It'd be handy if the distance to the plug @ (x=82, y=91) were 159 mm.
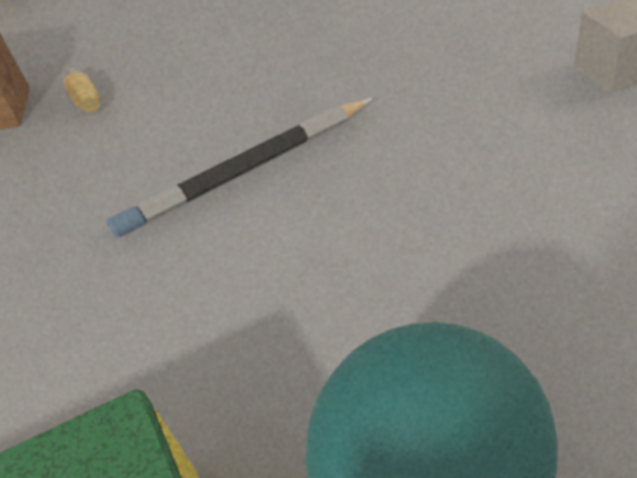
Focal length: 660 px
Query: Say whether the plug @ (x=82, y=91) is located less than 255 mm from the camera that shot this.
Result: no
